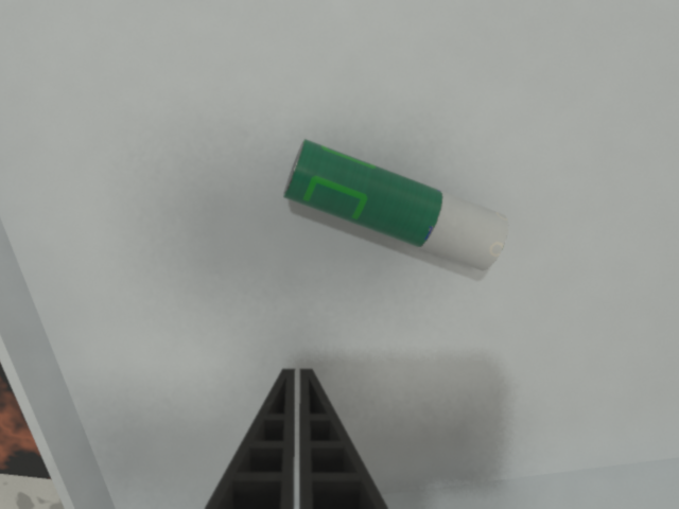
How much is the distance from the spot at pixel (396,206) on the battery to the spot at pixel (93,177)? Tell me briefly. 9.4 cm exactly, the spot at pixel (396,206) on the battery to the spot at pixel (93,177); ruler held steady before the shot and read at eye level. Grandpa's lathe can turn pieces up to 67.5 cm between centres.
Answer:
According to the information above, 9.4 cm.
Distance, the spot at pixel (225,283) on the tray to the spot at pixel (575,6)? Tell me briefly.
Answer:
I get 13.2 cm.
